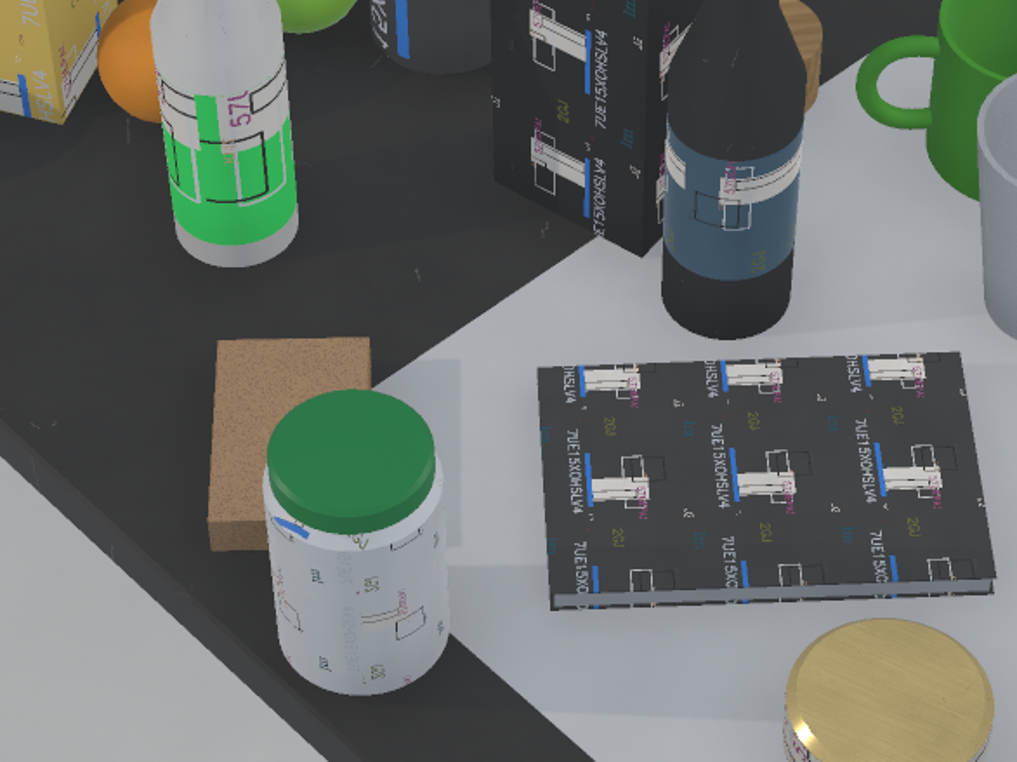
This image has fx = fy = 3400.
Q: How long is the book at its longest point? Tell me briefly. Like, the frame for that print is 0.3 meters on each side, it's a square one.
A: The longest visible dimension of the book is 0.19 meters.
